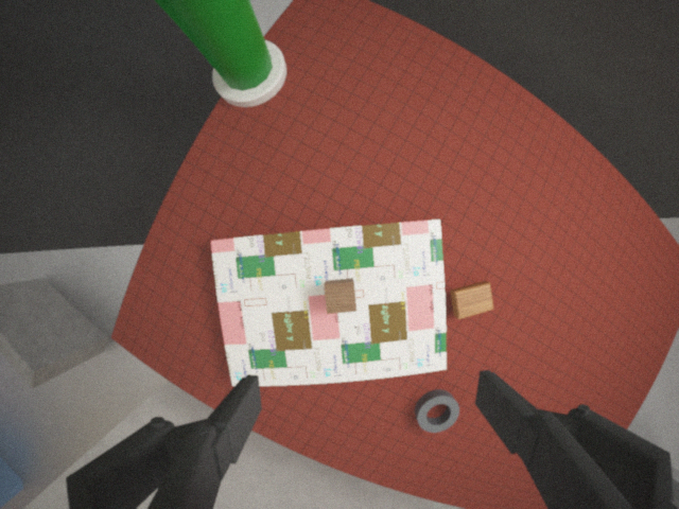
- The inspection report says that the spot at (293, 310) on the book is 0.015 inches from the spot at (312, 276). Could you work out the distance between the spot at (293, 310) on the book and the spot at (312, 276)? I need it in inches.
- Roughly 1.7 inches. The 0.015 inches figure must have the wrong number or unit.
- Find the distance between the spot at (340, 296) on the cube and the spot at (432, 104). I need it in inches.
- 9.9 inches
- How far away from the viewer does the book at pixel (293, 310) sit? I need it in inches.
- 13.4 inches
